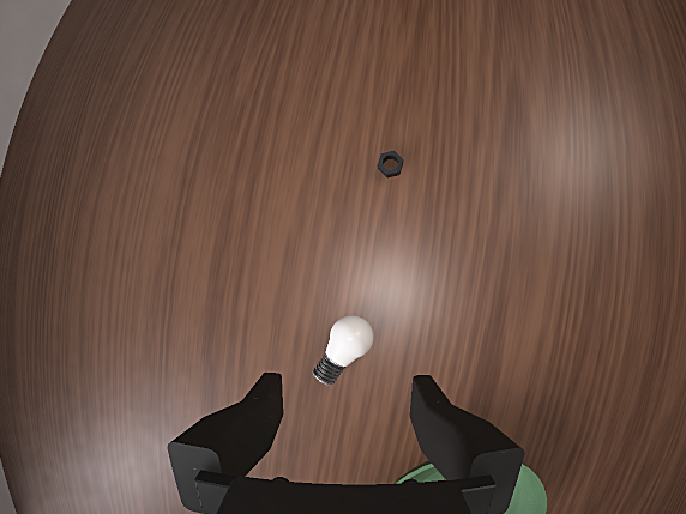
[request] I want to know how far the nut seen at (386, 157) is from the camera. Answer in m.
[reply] Its depth is about 0.233 m.
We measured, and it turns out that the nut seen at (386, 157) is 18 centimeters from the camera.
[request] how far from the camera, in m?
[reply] It's 0.18 m away.
